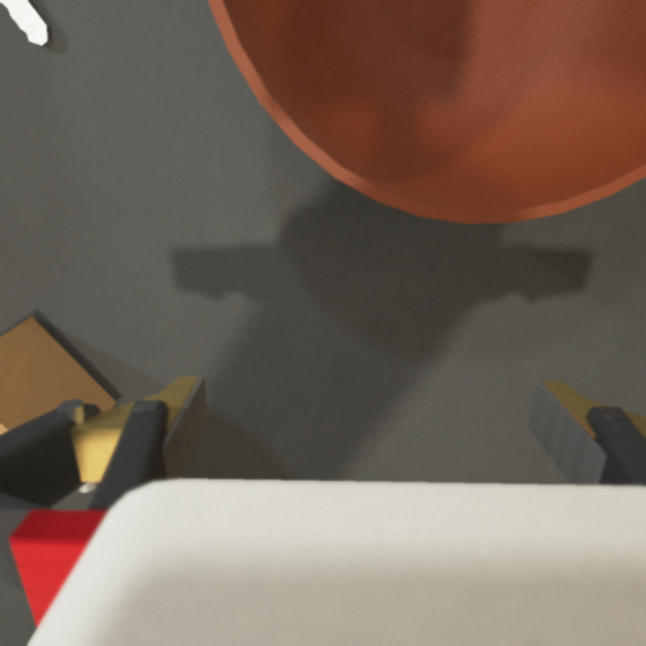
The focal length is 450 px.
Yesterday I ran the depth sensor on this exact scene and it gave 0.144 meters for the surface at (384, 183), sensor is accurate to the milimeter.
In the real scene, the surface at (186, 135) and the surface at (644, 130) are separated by 0.167 meters, point to point.
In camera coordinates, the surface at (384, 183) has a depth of 0.144 meters.
